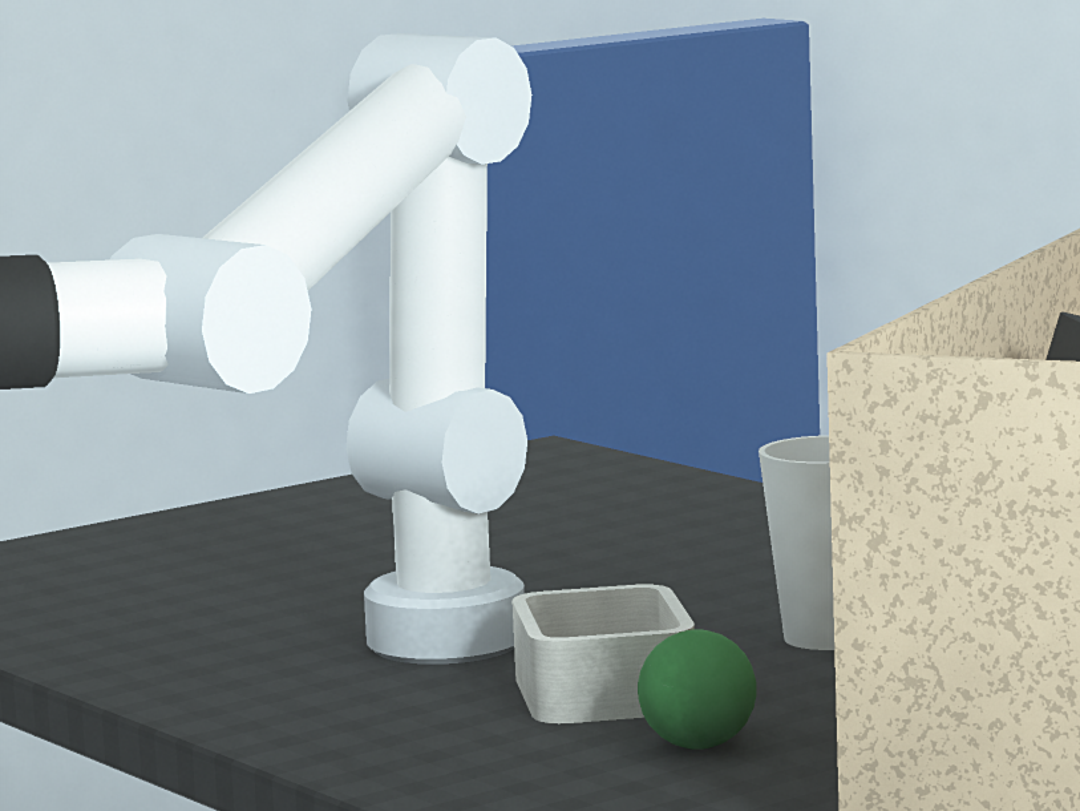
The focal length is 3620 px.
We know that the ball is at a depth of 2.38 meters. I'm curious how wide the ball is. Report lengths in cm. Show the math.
Depth ≈ 238.0 cm (as stated)
Endpoints: (655, 730), (738, 647)
Span in the image = √((738 - 655)² + (730 - 647)²) = 117 px
Physical span = depth · span in the image / focal length = 238.0 · 117 / 3620 = 7.7 cm
